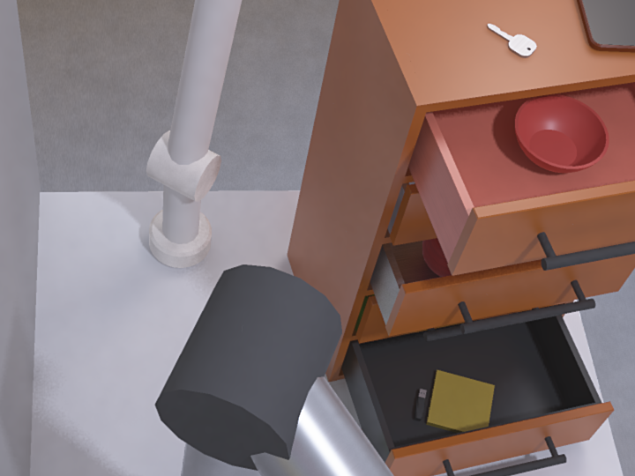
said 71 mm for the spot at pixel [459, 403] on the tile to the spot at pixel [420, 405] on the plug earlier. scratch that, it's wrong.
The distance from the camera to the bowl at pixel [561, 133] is 1101 mm.
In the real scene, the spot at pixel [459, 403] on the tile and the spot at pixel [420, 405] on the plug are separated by 53 mm, point to point.
